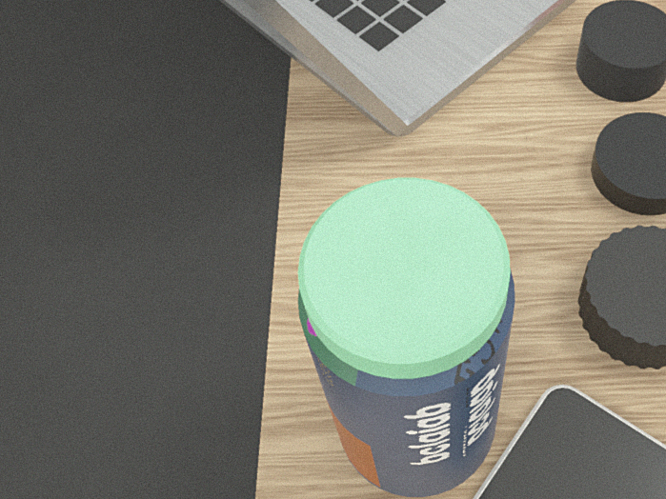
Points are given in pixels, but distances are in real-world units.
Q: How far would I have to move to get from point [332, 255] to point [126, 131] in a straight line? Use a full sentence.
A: The vector from point [332, 255] to point [126, 131] has a length of 0.26 meters.
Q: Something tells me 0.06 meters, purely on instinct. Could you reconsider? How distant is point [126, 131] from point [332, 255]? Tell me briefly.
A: Straight-line distance, point [332, 255] to point [126, 131]: 0.26 meters.
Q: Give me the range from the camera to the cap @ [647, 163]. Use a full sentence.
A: The distance between the lens and the cap @ [647, 163] is 0.4 meters.
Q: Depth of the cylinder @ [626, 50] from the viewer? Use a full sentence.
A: The scene depth at the cylinder @ [626, 50] is 0.42 meters.
